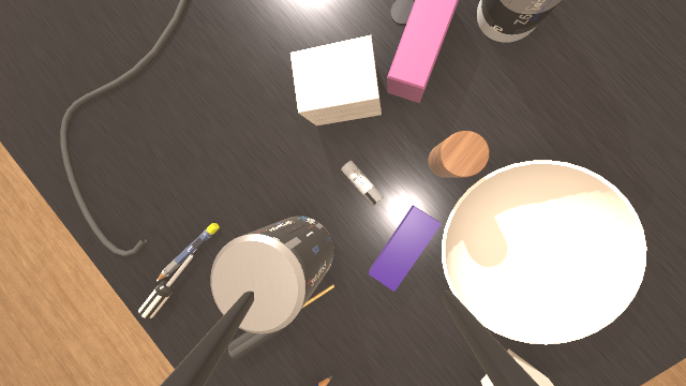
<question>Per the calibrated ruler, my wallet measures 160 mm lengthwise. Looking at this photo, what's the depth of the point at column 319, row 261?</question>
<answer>Roughly 246 mm</answer>
